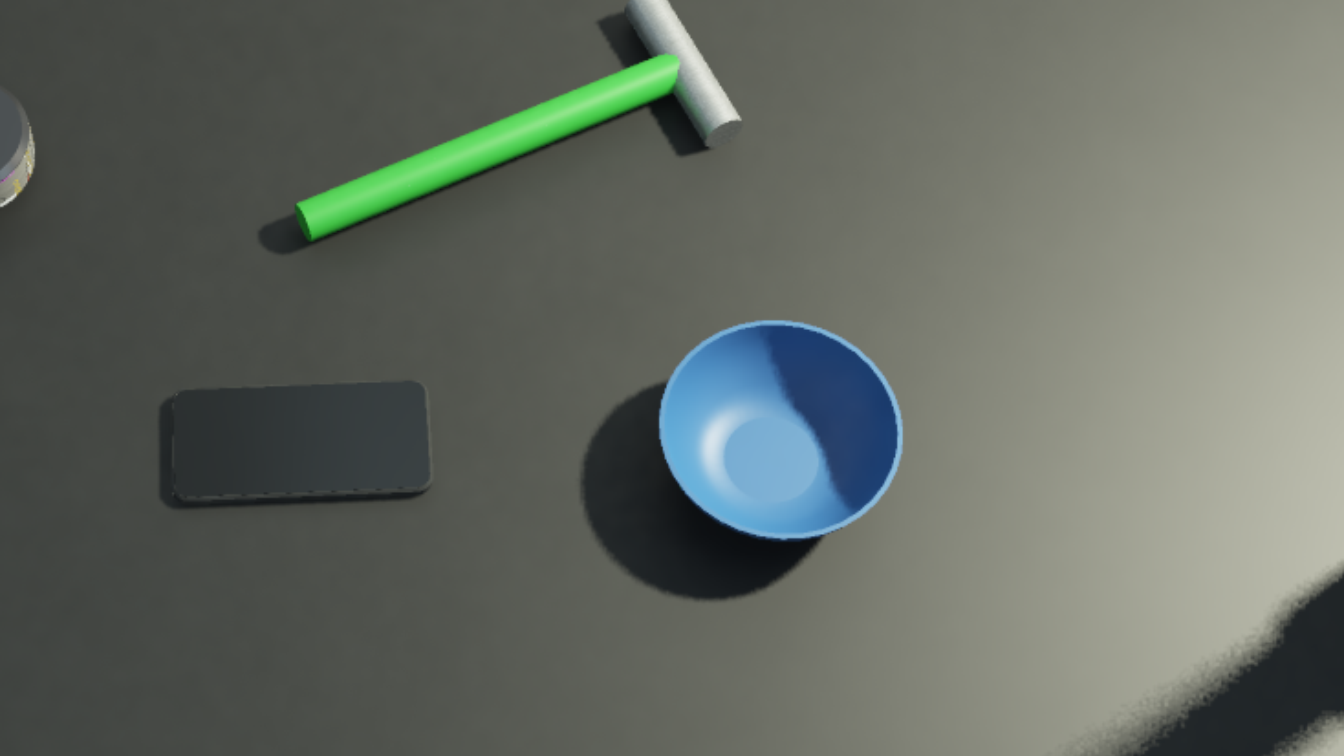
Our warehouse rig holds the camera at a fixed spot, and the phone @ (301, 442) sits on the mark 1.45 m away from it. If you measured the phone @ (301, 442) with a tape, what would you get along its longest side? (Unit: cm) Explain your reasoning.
Depth = 145.0 cm (as stated)
Edge pixels: (170, 447), (430, 436)
Apparent size = sqrt((430 - 170)^2 + (447 - 436)^2) = 260 px
Focal length ≈ 2570 px
True size = depth * apparent size / focal length = 145.0 * 260 / 2570 = 14.7 cm
